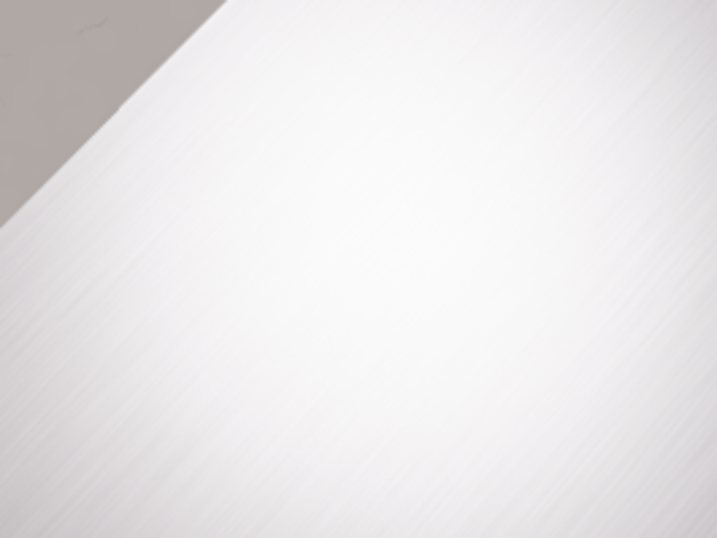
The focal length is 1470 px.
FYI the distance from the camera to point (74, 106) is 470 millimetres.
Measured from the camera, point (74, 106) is 470 millimetres away.
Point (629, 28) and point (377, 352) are 128 millimetres apart.
